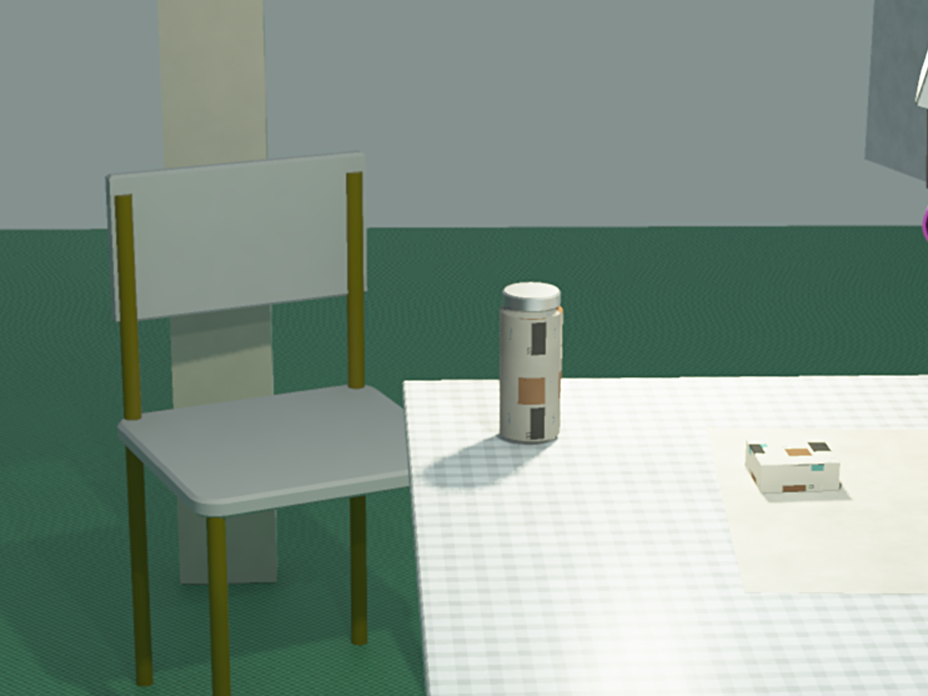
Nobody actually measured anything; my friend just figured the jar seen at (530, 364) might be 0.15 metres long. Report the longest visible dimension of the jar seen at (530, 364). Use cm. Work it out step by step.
Distance ≈ 237.5 cm
Edges: (529, 444), (531, 283)
Size in pixels = sqrt((531 - 529)^2 + (444 - 283)^2) = 161 px
Focal length ≈ 2410 px
Physical size = distance * size in pixels / focal length = 237.5 * 161 / 2410 = 15.9 cm
